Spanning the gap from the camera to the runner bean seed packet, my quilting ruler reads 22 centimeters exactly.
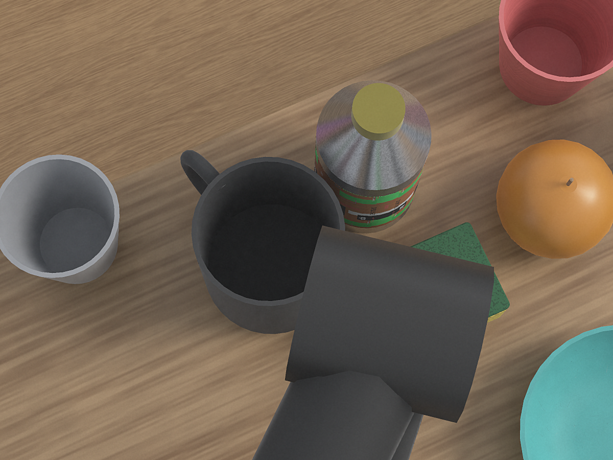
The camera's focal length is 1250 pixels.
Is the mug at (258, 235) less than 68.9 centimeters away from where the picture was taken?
no
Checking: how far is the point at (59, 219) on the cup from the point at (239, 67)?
Roughly 90.7 centimeters in a straight line.
